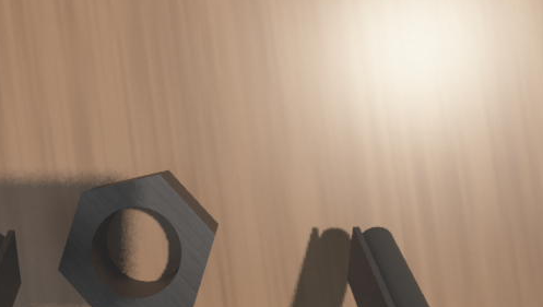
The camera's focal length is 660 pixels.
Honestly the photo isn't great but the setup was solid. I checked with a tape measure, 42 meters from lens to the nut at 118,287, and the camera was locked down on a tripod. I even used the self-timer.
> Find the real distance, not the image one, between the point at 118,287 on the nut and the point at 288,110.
0.059 meters
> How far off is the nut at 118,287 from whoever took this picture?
42 meters can't be right. It looks like about 0.153 meters.
